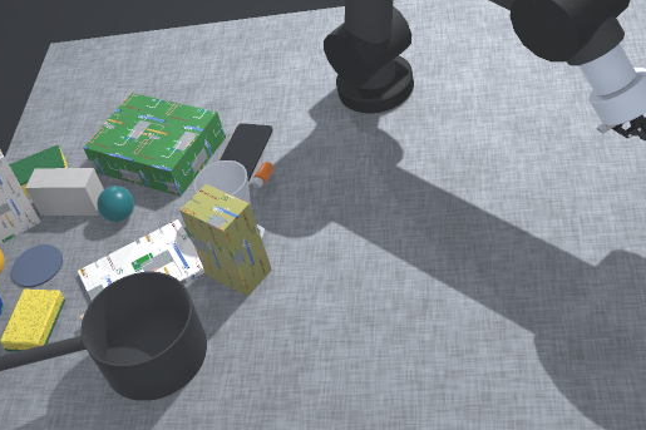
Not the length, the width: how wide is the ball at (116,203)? About 0.06 m
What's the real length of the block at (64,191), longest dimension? About 0.13 m
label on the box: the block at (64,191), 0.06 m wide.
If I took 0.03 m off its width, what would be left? 0.03 m
